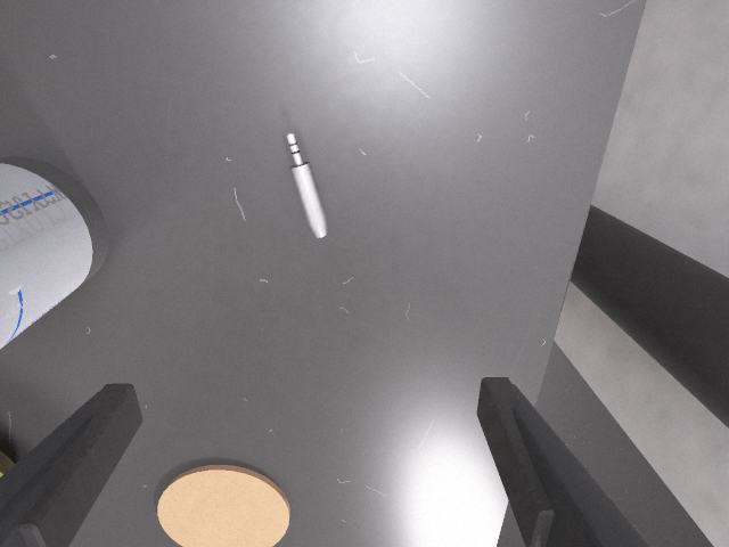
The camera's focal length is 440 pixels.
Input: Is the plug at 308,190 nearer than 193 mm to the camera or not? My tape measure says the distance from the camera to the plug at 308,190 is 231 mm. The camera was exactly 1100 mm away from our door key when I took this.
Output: no
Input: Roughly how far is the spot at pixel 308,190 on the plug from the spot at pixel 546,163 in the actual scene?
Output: about 131 mm
